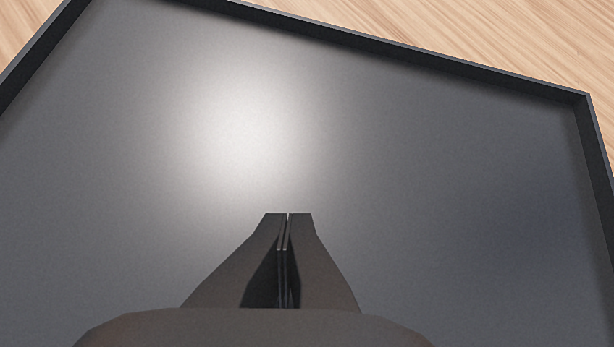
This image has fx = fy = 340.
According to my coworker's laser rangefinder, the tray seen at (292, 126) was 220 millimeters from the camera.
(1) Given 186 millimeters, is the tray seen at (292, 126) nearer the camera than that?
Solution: No
